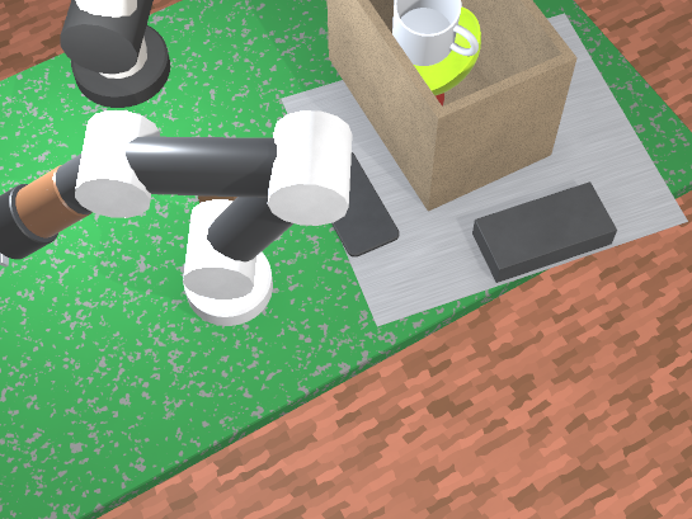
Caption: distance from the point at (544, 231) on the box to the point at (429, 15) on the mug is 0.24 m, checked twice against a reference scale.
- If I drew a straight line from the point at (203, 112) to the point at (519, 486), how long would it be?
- around 0.68 m
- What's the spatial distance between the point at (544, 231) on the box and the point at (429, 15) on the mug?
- 0.24 m
